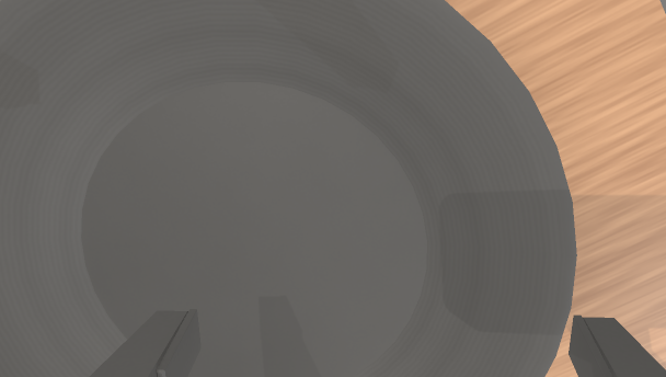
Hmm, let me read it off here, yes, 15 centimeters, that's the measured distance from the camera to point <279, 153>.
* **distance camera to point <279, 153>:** 15 centimeters.
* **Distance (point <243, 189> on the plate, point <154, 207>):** 2 centimeters.
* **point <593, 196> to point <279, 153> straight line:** 8 centimeters.
